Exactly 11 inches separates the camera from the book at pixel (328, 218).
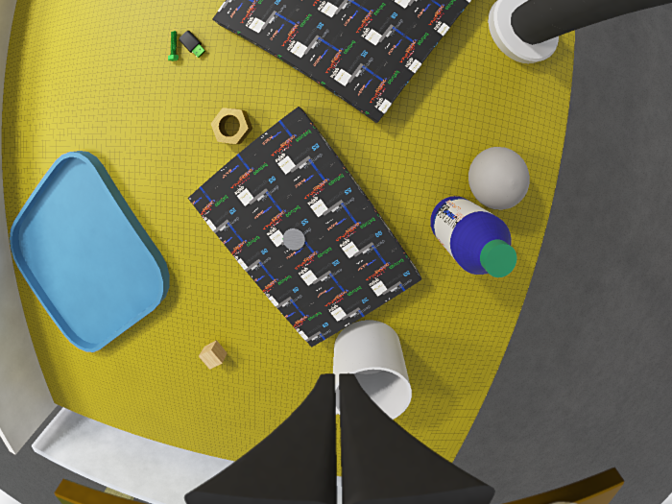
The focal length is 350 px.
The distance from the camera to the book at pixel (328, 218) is 11 inches.
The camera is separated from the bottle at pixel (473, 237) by 8.6 inches.
